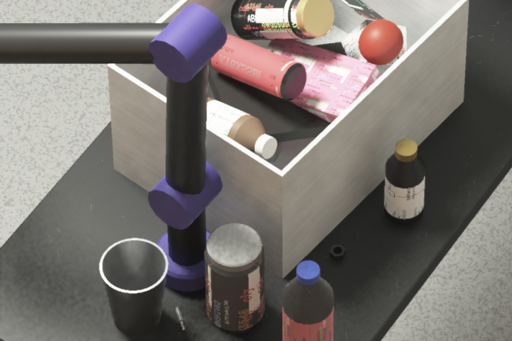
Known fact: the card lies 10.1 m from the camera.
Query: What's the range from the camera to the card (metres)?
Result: 10.1 m.
